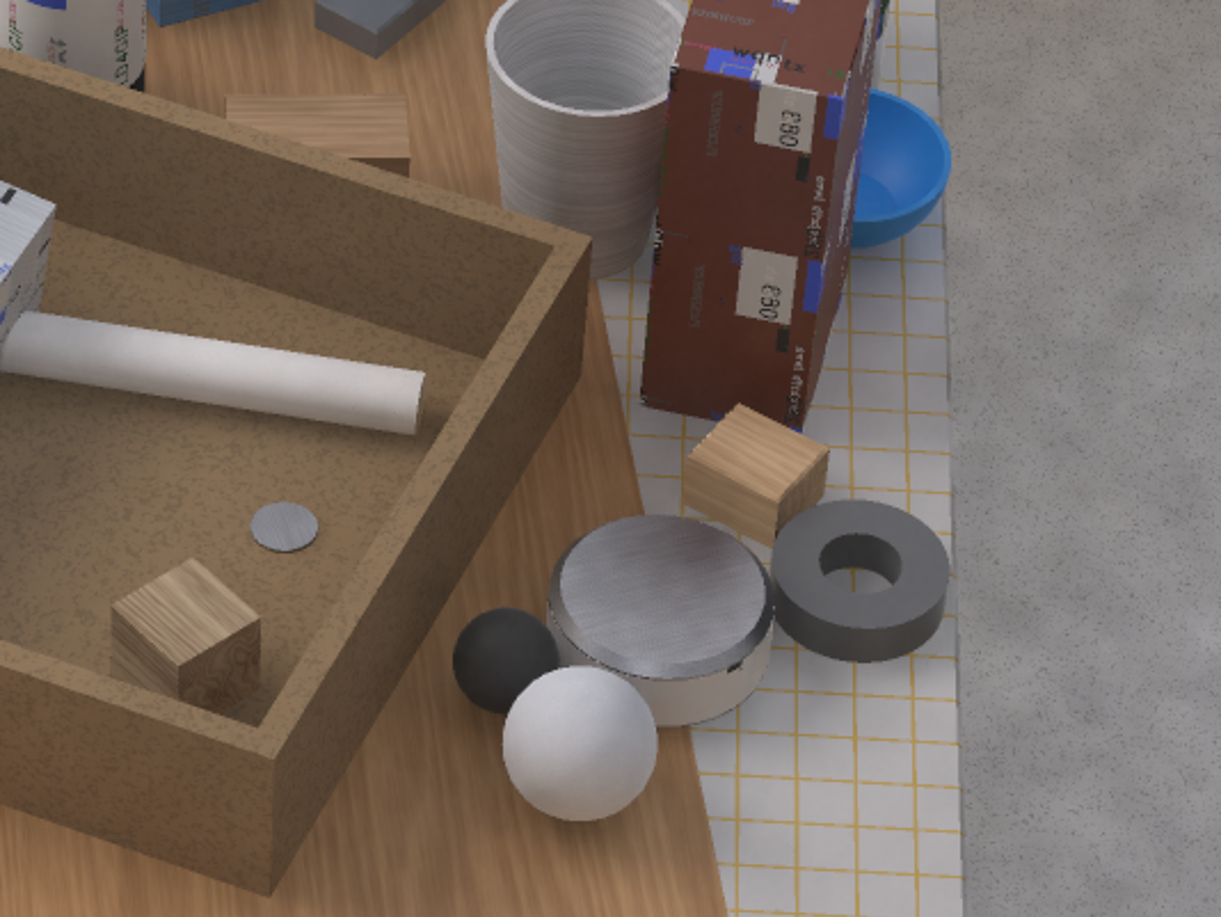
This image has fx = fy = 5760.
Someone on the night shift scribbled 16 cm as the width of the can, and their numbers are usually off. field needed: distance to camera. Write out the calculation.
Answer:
Actual size ~ 8.7 cm
Endpoints: (564, 555), (763, 671)
Apparent size = sqrt((763 - 564)**2 + (671 - 555)**2) = 230 px
Distance from the camera = focal length * actual size / apparent size = 5760 * 8.7 / 230 = 217.9 cm
